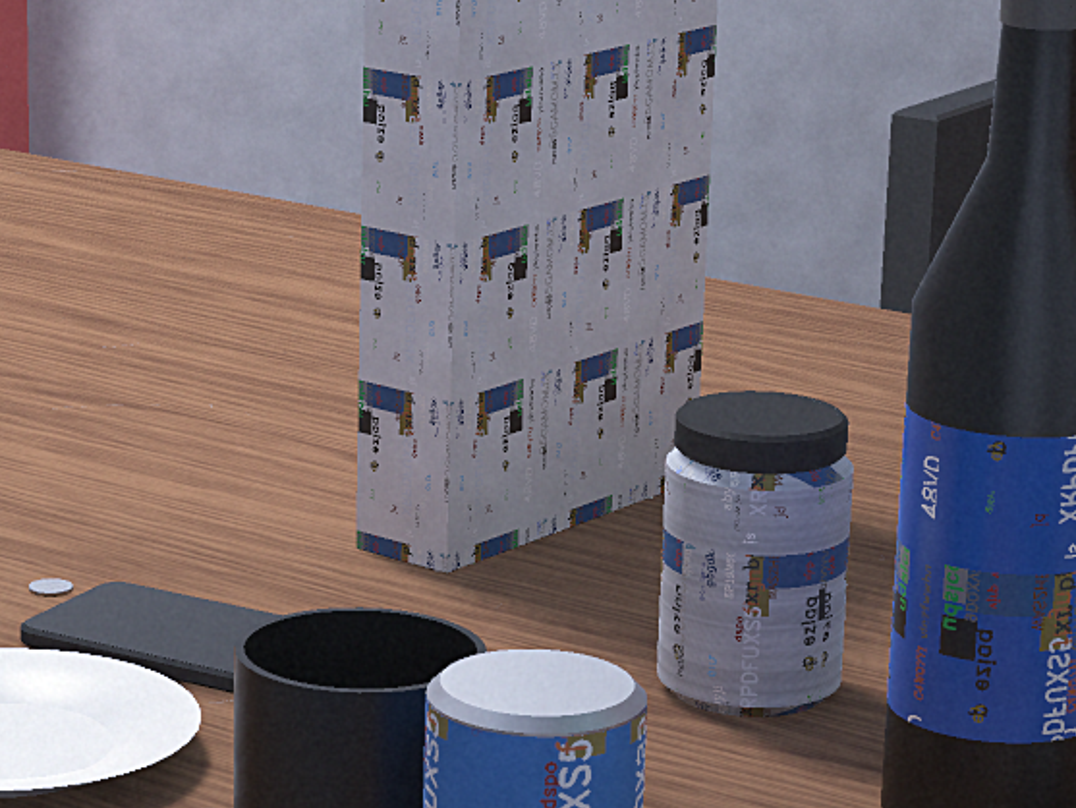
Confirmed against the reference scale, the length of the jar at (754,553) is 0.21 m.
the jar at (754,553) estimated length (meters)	0.21
